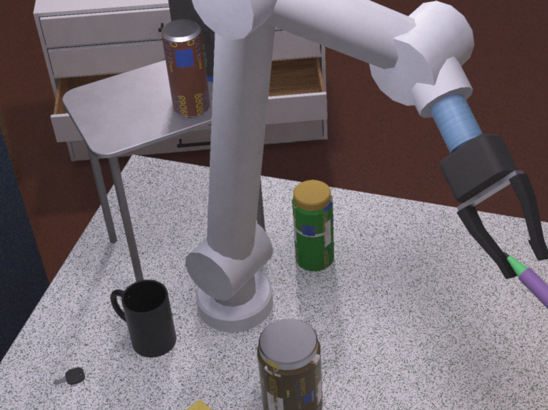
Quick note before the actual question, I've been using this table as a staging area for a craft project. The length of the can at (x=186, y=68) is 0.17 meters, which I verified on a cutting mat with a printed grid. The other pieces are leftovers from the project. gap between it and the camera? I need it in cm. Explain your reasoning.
Actual size = 17.0 cm (from the question)
Opposite edges: (179, 20), (193, 117)
Size in the image = sqrt((193 - 179)^2 + (117 - 20)^2) = 98 px
Focal length ≈ 1000 px
Depth = focal length * actual size / size in the image = 1000 * 17.0 / 98 = 173.5 cm
